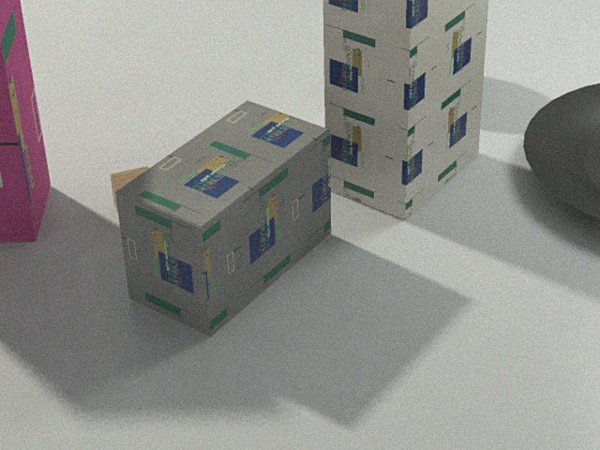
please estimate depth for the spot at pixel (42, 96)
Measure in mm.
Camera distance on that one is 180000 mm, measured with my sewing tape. It looks closer to 962 mm, so I'd double-check that 180000 mm.
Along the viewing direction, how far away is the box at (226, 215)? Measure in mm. 705 mm
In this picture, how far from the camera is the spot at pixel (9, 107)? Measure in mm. 755 mm
